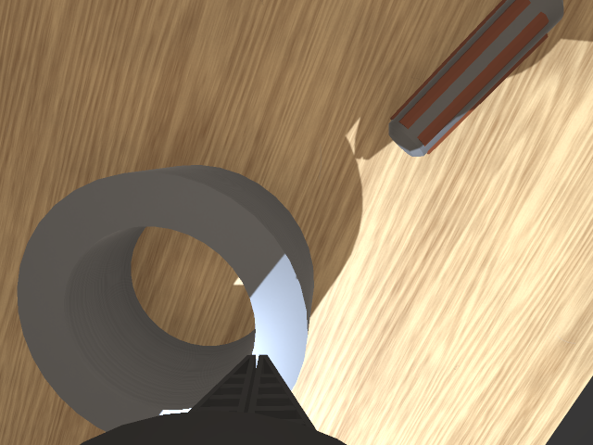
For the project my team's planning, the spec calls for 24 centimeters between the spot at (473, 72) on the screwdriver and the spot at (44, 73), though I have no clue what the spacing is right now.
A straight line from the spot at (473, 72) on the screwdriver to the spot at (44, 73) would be 18.9 centimeters long.
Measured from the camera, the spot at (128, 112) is 17.1 centimeters away.
